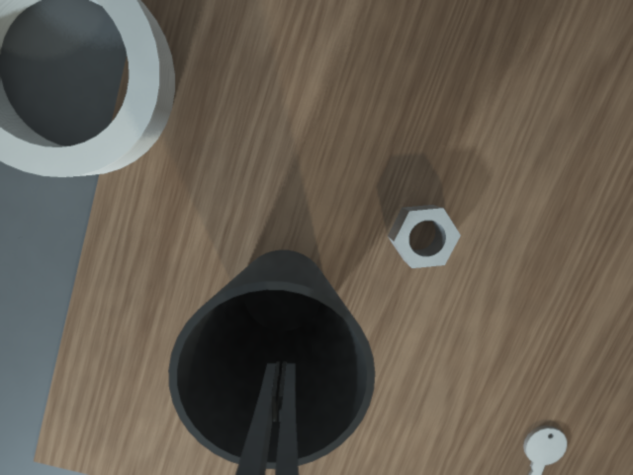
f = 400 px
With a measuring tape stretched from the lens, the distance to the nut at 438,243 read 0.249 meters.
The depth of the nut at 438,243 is 0.249 meters.
